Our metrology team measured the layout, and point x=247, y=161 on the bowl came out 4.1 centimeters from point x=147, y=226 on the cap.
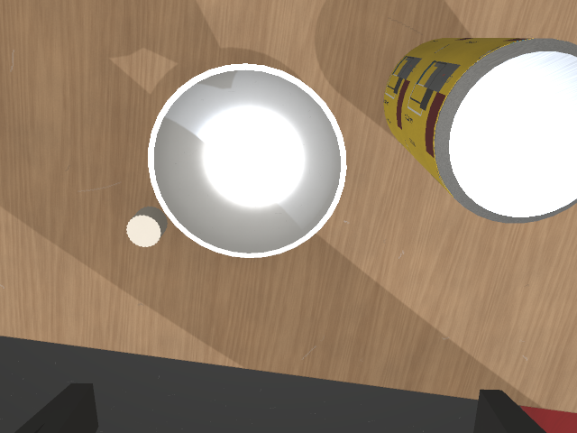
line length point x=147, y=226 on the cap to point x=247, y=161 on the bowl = 4.1 centimeters
